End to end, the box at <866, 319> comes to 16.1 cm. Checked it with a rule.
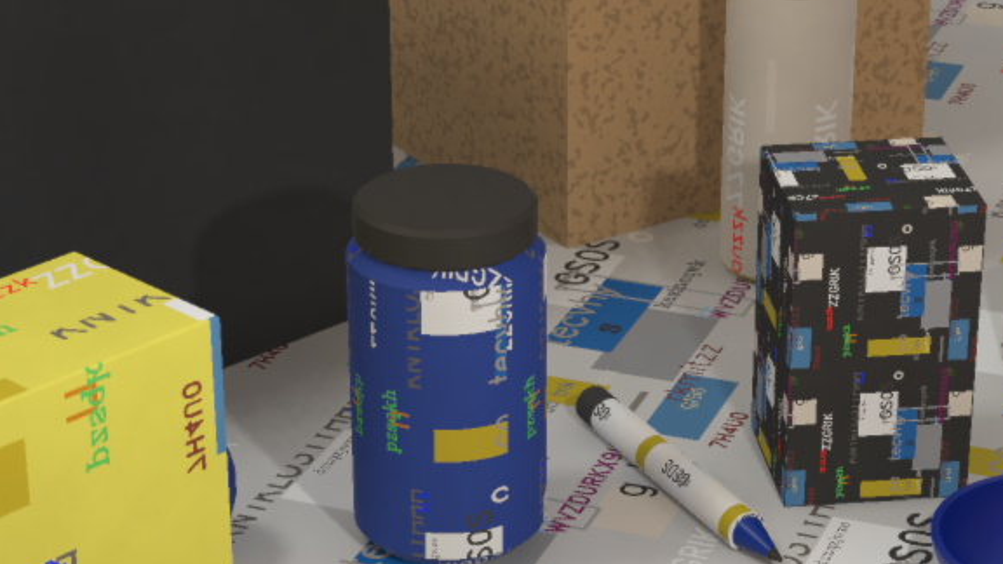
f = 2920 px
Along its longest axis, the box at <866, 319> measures 16.1 cm.
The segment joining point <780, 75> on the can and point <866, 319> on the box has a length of 22.9 cm.
